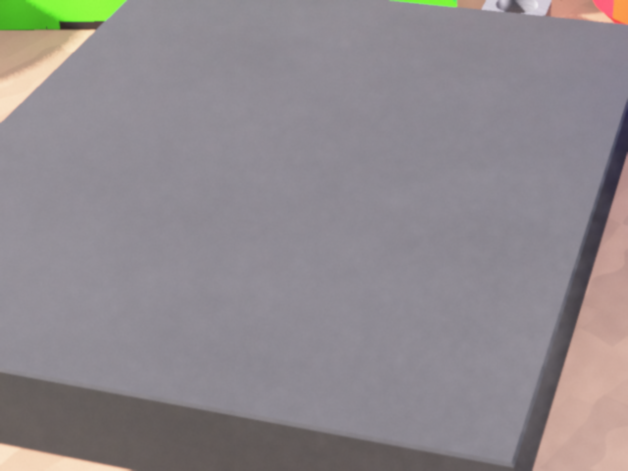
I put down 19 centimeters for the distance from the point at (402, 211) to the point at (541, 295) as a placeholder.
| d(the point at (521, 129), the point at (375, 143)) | 5 centimeters. |
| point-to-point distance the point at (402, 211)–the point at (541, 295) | 6 centimeters. |
